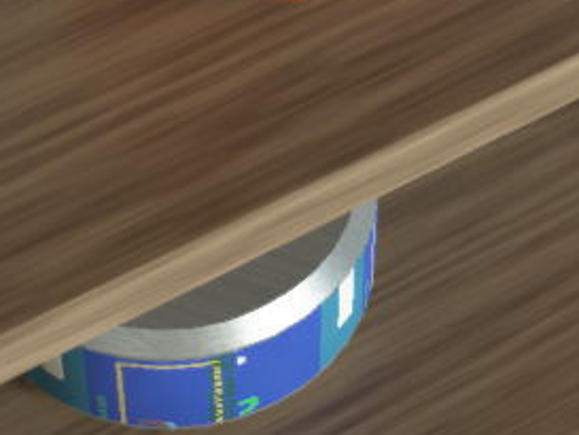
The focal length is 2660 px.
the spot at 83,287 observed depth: 0.383 m
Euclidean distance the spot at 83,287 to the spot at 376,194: 0.051 m
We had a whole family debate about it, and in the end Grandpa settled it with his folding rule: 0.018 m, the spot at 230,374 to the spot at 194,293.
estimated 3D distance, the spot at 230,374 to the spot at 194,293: 0.018 m
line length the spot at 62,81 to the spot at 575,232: 0.192 m
